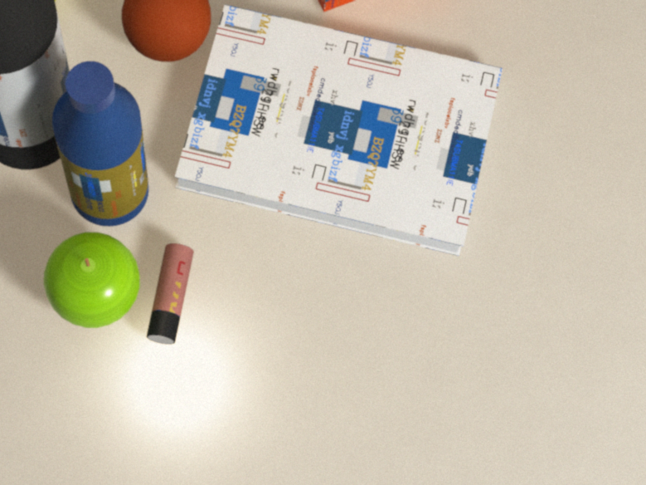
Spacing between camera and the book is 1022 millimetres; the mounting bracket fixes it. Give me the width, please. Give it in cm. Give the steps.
Depth = 102.2 cm (given)
Opposite edges: (316, 221), (360, 36)
Span in the image = sqrt((360 - 316)^2 + (221 - 36)^2) = 190 px
Focal length ≈ 1390 px
Physical span = depth * span in the image / focal length = 102.2 * 190 / 1390 = 14.0 cm
